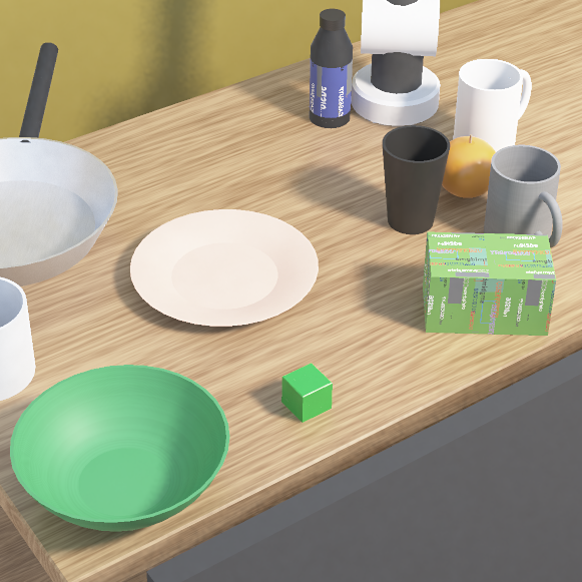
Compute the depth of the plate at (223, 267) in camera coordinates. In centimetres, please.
147
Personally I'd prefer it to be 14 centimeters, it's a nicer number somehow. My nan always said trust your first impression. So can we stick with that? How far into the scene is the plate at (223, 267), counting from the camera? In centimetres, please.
147
